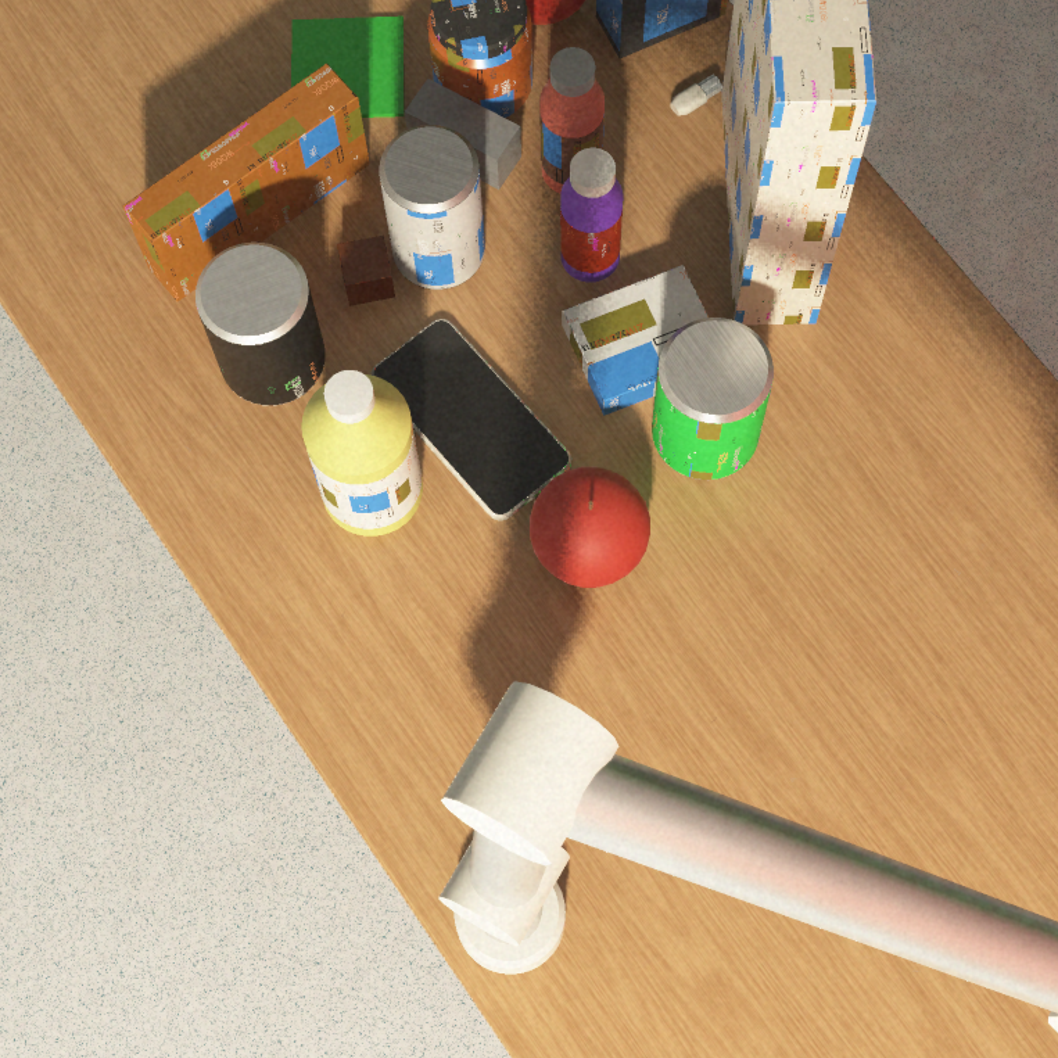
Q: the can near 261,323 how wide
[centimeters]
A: 7
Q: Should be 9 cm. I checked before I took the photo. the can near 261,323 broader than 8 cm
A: yes
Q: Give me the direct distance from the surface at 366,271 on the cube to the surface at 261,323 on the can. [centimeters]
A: 16
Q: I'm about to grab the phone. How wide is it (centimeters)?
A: 9
